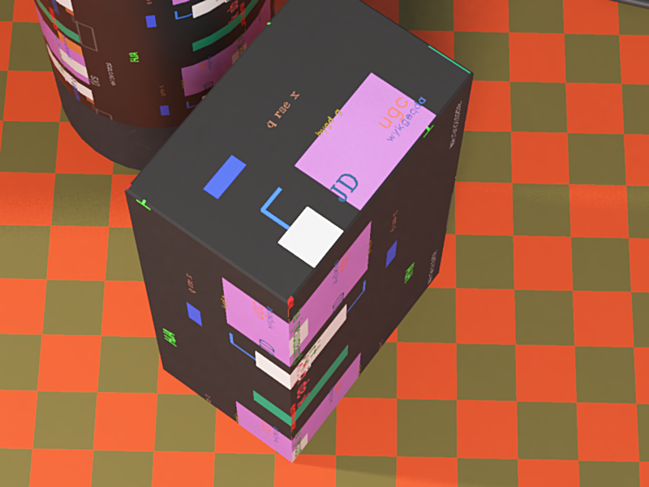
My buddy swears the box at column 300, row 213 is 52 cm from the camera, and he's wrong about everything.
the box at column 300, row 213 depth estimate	55.4 cm
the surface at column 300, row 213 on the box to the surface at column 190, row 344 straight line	11.5 cm
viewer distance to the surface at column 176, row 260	58.1 cm
